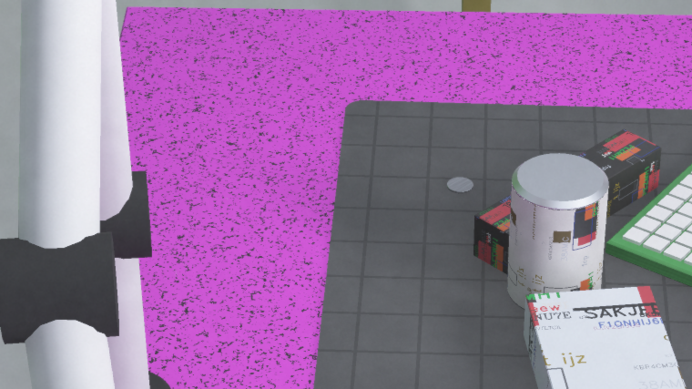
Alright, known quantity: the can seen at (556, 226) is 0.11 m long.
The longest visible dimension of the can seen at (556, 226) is 0.11 m.
